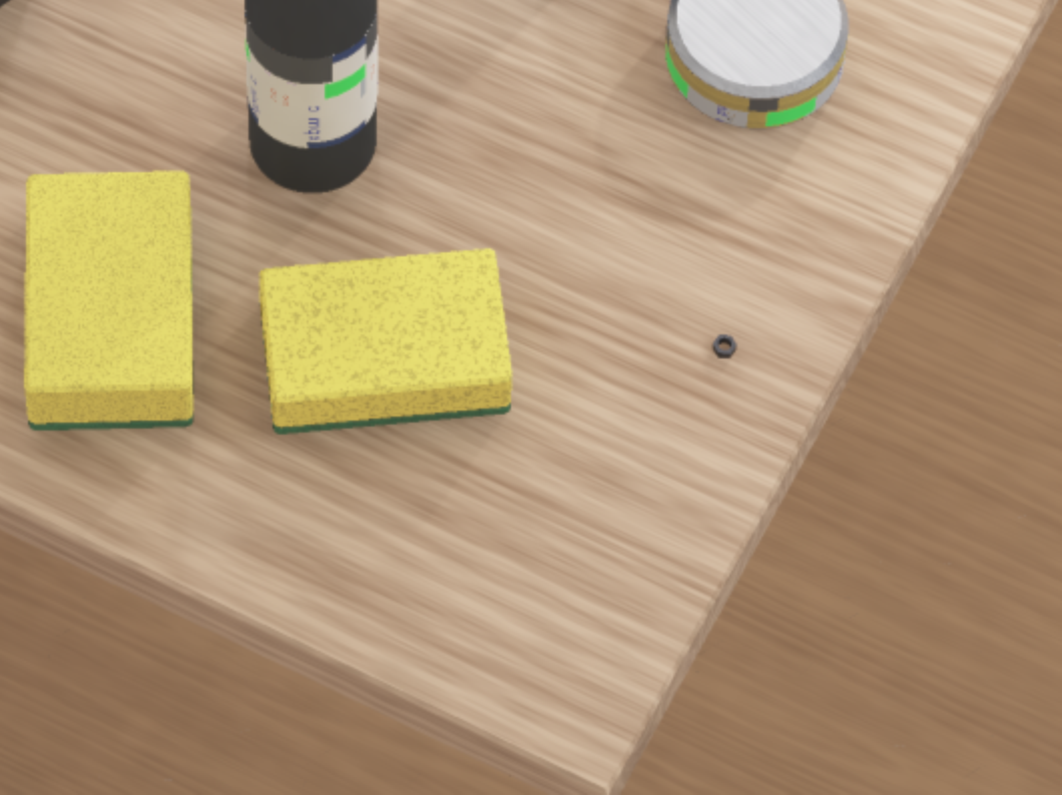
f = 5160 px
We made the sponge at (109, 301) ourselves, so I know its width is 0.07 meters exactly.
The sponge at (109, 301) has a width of 0.07 meters.
